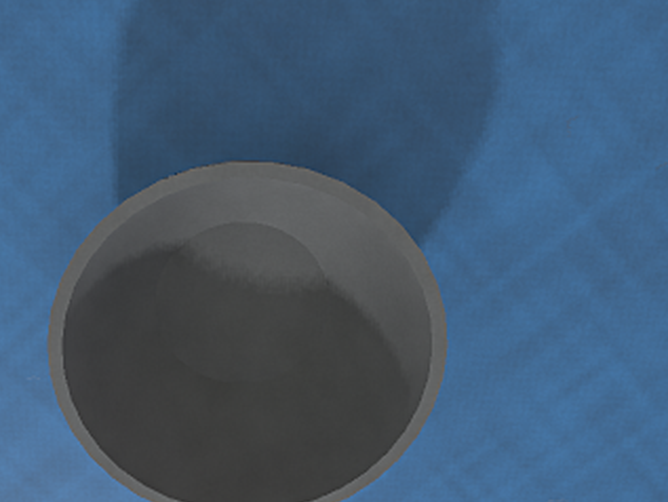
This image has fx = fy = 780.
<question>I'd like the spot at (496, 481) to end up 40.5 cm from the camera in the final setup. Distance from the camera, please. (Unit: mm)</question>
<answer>213 mm</answer>
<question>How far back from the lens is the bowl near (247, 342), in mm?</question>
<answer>186 mm</answer>
